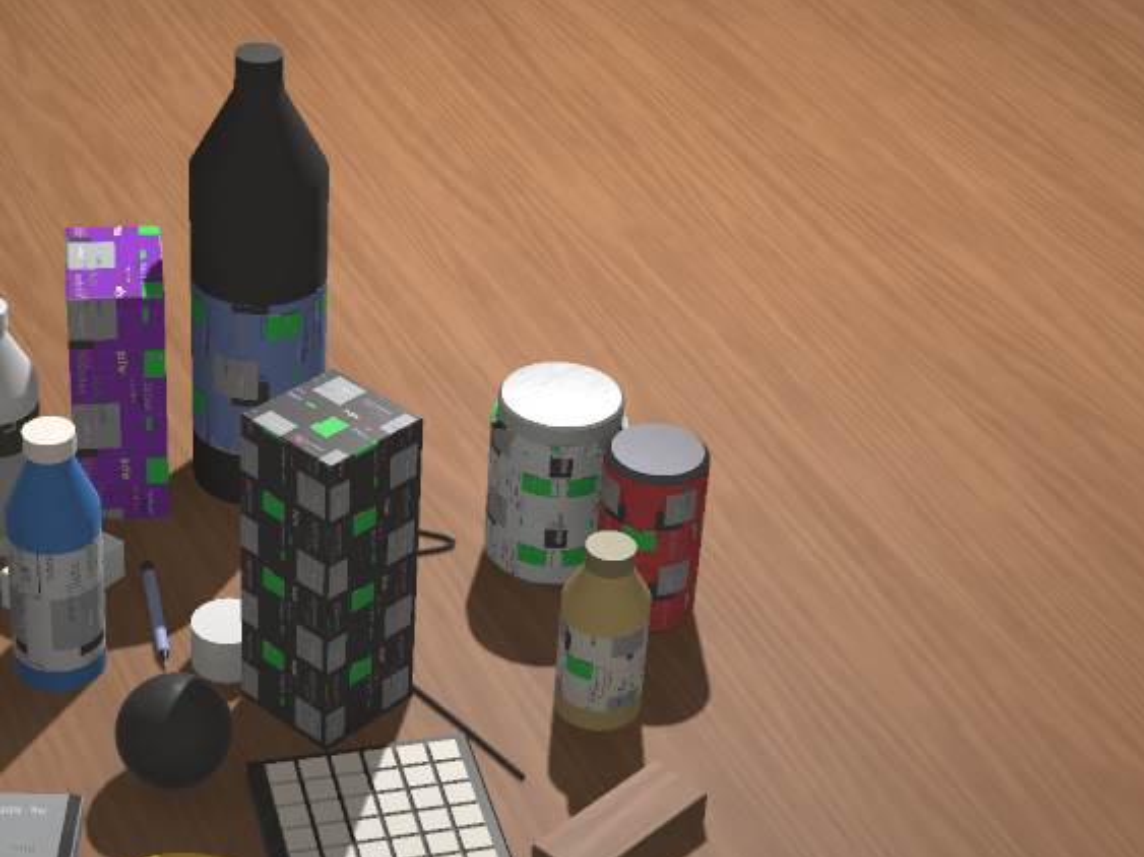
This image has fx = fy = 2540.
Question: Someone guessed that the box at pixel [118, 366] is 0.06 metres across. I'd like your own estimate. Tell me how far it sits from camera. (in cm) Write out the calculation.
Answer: Actual size ≈ 5.9 cm
Edge pixels: (69, 374), (164, 371)
Apparent size = √((164 − 69)² + (374 − 371)²) = 95 px
Distance = focal length × actual size ÷ apparent size = 2540 × 5.9 ÷ 95 = 157.7 cm
